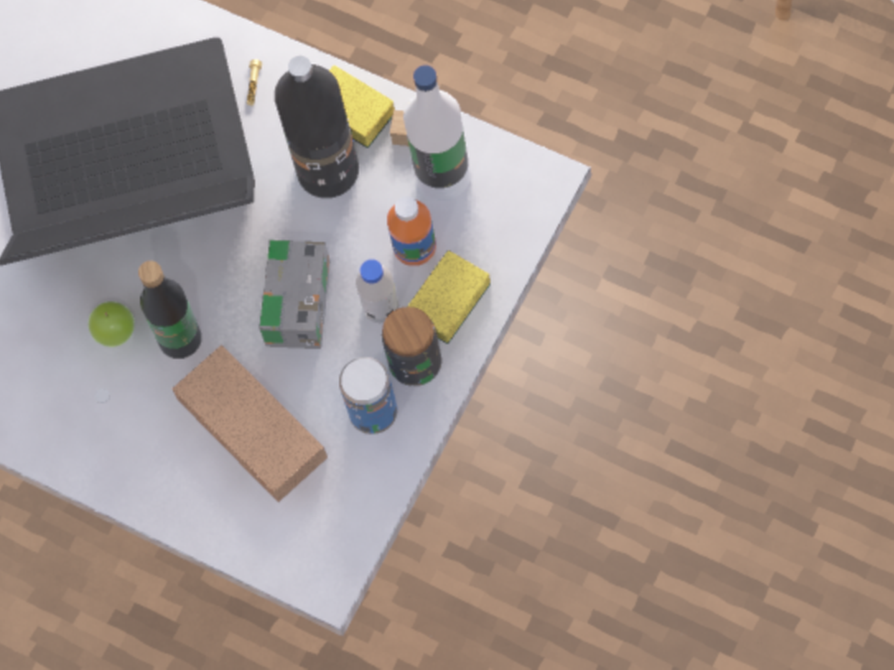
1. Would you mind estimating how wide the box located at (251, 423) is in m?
around 0.1 m
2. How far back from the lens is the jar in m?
around 3.5 m
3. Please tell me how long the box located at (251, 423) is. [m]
around 0.2 m
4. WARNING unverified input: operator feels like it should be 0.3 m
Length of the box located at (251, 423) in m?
around 0.2 m
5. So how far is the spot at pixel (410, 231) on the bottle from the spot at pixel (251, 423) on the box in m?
around 0.3 m
